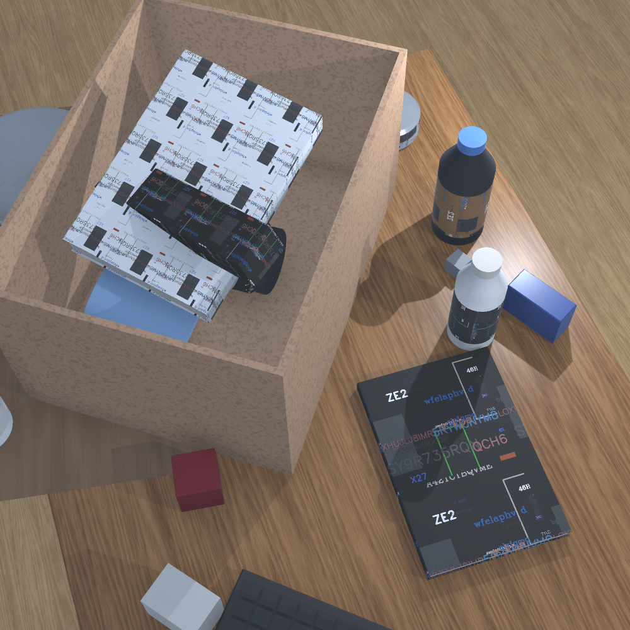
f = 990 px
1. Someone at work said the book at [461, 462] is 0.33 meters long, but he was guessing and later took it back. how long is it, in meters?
0.22 meters
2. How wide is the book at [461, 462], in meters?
0.15 meters
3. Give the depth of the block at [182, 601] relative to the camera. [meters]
0.91 meters
